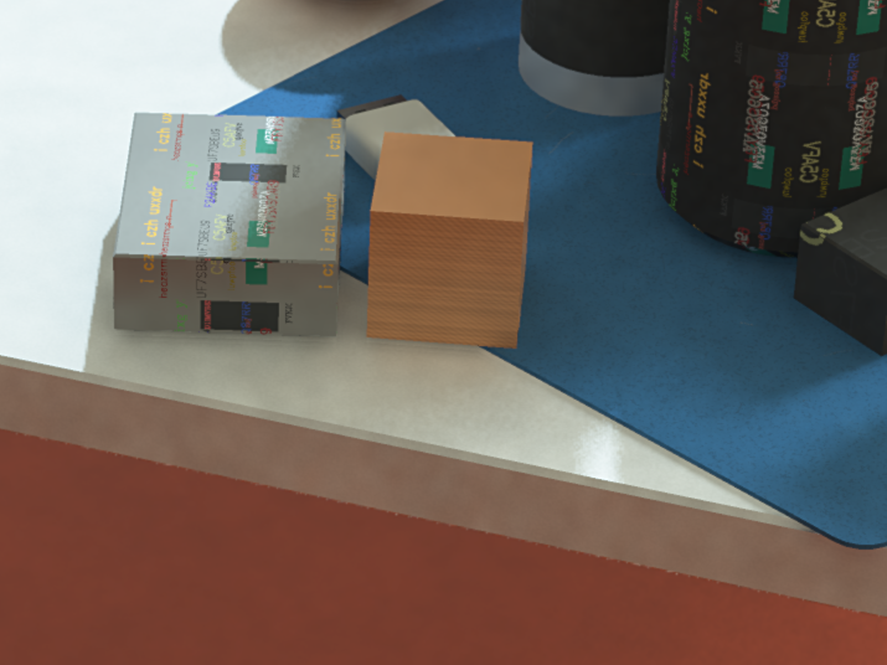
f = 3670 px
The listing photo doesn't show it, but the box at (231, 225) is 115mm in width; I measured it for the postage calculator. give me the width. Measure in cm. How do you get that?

Physical size = 11.5 cm (from the question)
No estimate is needed, so the answer is 11.5 cm.
